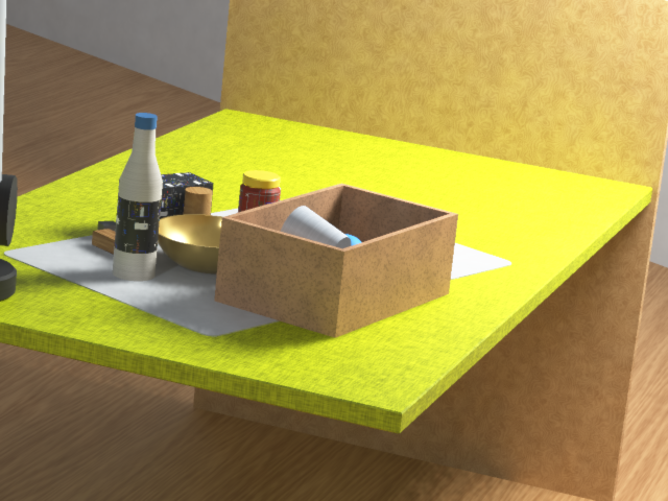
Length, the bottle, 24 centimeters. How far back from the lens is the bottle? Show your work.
Actual size: about 24.0 cm, as given
Opposite edges: (133, 280), (146, 113)
Apparent size = sqrt((146 - 133)^2 + (280 - 113)^2) = 168 px
Focal length: about 2230 px
Distance = focal length * actual size / apparent size = 2230 * 24.0 / 168 = 318.6 cm
